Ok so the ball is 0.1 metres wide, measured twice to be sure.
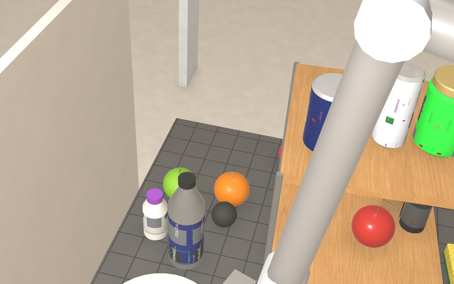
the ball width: 0.1 metres
